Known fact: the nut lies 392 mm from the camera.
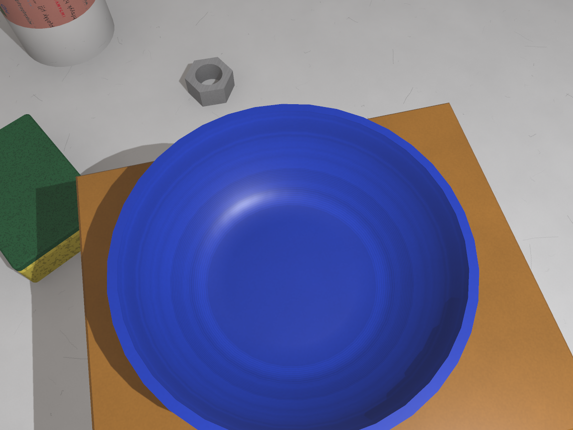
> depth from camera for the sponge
316 mm
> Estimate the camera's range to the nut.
392 mm
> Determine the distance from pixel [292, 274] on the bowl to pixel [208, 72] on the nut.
261 mm
